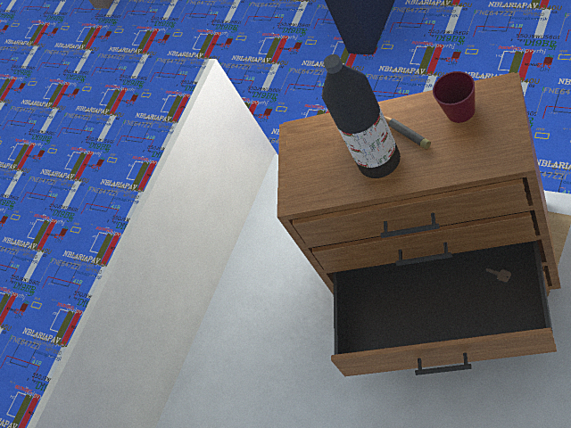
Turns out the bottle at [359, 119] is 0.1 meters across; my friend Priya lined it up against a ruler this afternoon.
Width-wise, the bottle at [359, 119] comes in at 0.1 meters.
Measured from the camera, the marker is 1.97 meters away.
